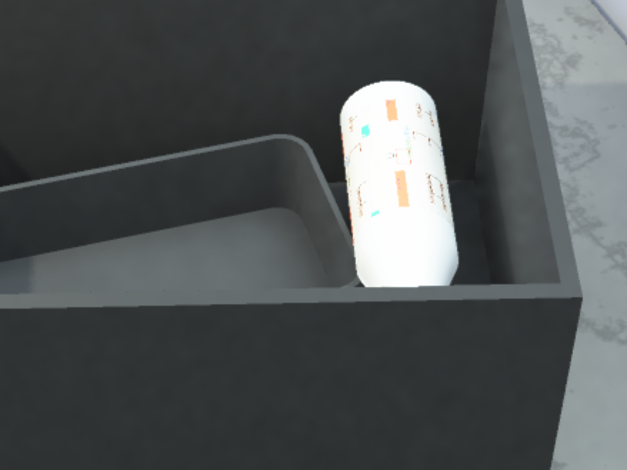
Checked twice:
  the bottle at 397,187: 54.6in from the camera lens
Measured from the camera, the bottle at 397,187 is 54.6in away.
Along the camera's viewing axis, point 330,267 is 58.2in out.
